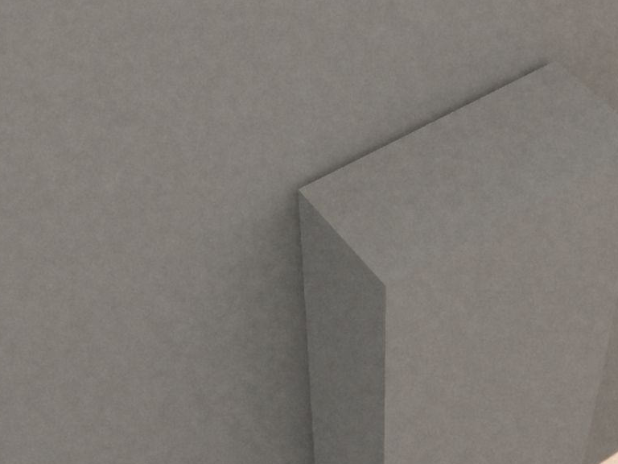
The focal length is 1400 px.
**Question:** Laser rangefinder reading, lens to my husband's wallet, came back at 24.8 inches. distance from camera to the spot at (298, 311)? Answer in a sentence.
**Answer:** The camera sees the spot at (298, 311) at a depth of 10.1 inches.

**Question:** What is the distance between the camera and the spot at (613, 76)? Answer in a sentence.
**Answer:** The distance from the camera to the spot at (613, 76) is 10.5 inches.

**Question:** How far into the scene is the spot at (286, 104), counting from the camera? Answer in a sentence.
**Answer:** The distance between the lens and the spot at (286, 104) is 8.5 inches.

